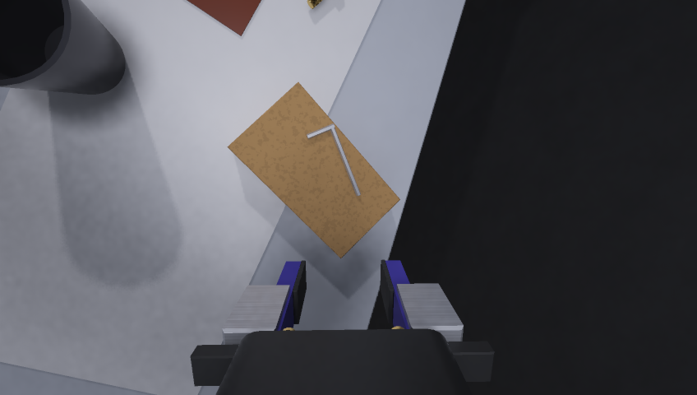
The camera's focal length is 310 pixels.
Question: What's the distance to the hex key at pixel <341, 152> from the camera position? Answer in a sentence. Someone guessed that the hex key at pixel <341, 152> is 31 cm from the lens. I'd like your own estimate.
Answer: The hex key at pixel <341, 152> sits about 26 cm away.

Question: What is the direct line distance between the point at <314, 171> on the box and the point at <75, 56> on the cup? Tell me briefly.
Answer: Roughly 16 cm in a straight line.

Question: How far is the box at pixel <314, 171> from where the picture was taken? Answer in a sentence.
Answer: I'd estimate 26 cm.

